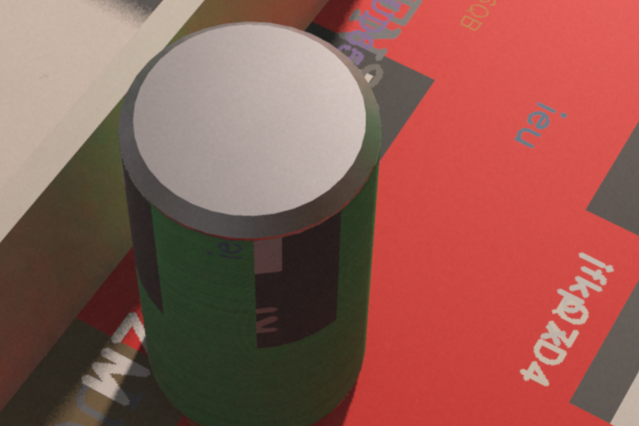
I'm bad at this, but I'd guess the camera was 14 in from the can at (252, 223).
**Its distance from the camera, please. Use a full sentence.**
The depth of the can at (252, 223) is 18 in.

